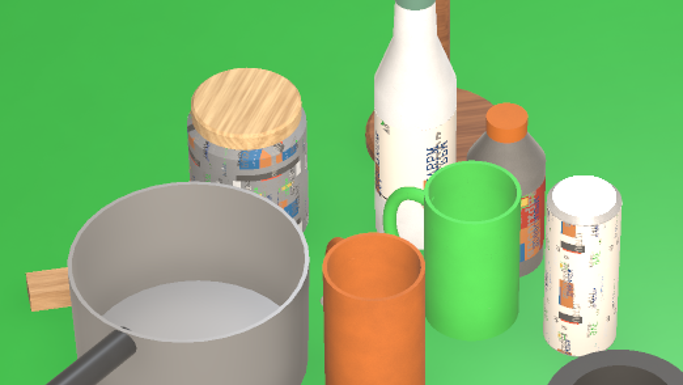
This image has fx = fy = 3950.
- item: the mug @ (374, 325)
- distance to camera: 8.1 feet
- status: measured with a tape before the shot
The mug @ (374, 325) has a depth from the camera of 8.1 feet.
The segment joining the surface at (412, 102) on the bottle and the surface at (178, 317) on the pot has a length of 0.7 feet.
